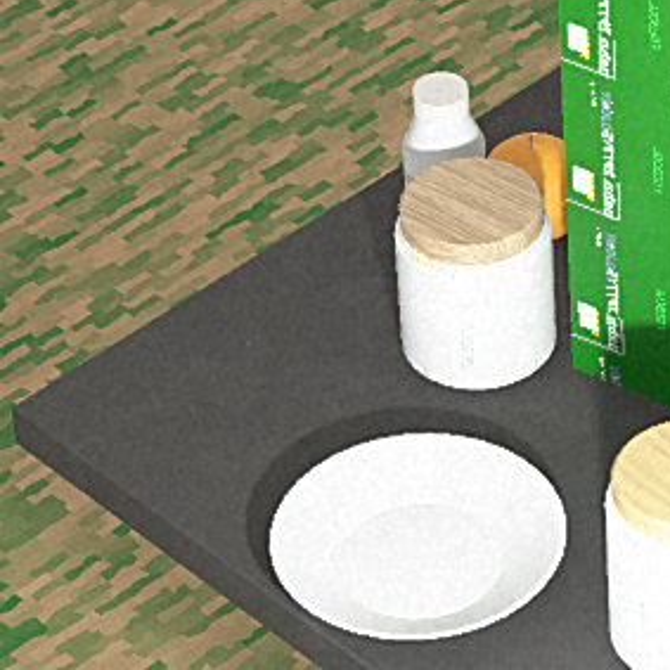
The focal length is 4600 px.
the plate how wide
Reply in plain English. The physical width of the plate comes out to 0.15 m.
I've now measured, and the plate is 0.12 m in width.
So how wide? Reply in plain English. The plate has a width of 0.12 m.
